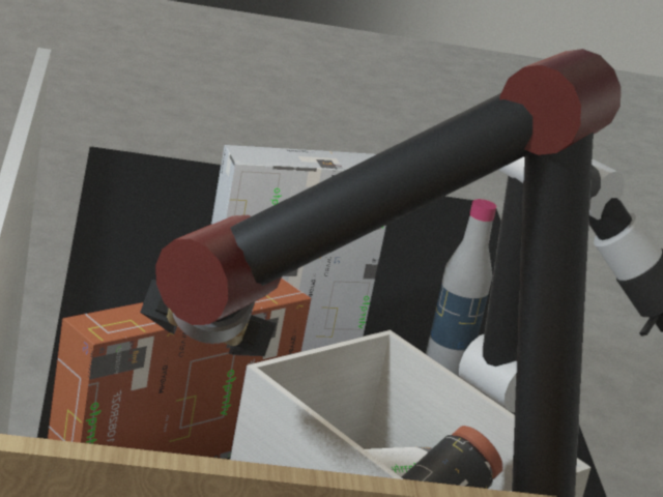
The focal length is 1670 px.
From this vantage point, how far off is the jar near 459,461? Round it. Maybe 5 feet.
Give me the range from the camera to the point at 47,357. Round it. That's 12 feet.
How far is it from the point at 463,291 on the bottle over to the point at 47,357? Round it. It comes to 6 feet.
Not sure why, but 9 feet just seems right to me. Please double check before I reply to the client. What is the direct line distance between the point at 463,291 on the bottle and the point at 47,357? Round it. The distance is about 6 feet.
